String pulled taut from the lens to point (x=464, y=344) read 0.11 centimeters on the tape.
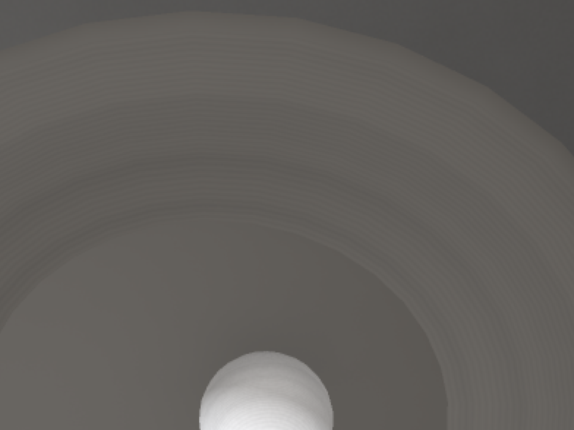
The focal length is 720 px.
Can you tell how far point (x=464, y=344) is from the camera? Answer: It looks closer to 16.8 centimeters, so I'd double-check that 0.11 centimeters.
